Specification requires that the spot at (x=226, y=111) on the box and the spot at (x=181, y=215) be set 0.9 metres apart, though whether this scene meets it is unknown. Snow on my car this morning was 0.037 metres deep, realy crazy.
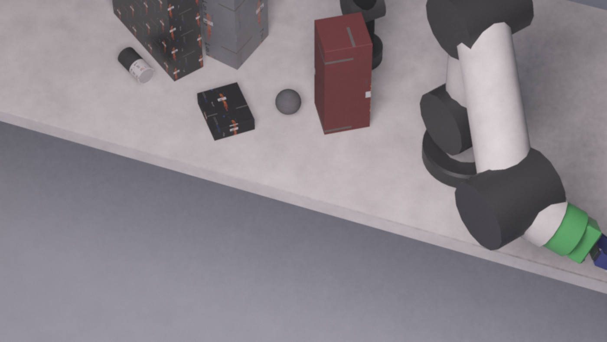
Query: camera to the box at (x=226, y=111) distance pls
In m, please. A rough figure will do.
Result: 2.9 metres
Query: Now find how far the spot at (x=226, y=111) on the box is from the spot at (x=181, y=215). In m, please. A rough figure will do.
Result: 0.8 metres
